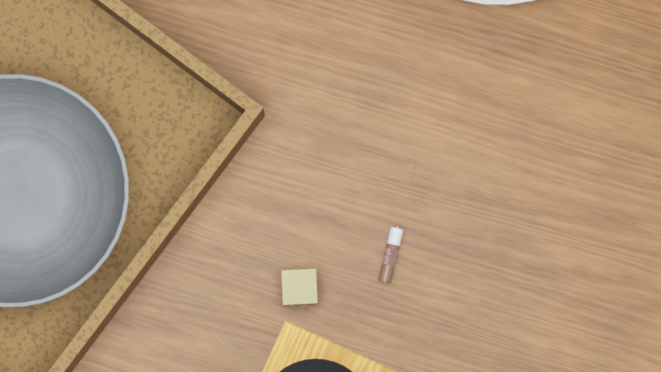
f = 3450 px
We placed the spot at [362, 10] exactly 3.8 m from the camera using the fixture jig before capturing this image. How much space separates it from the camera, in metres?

3.8 m

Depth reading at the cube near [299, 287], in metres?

about 3.74 m

